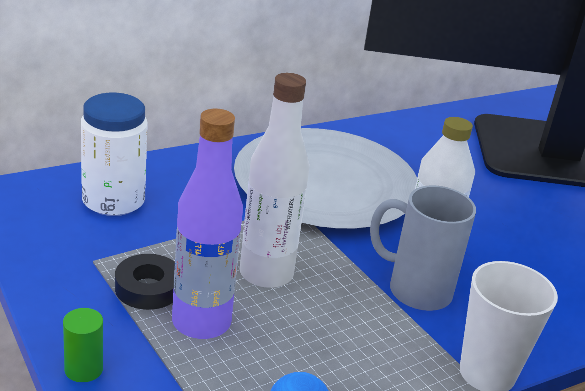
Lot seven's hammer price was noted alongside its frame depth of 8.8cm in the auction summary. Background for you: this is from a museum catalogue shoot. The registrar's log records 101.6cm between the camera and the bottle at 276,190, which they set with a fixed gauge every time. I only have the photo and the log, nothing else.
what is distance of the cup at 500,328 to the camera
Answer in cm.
~92.3 cm
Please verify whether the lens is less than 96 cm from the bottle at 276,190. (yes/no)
no
